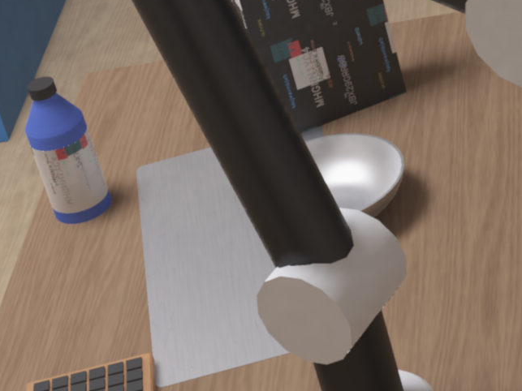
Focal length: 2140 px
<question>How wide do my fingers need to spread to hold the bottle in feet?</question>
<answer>0.2 feet</answer>
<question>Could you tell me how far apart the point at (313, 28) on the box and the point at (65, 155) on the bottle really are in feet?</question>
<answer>1 foot</answer>
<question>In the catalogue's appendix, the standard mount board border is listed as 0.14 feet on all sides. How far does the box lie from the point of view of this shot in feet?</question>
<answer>7.9 feet</answer>
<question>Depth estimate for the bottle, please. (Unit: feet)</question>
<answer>7.7 feet</answer>
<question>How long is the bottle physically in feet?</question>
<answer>0.6 feet</answer>
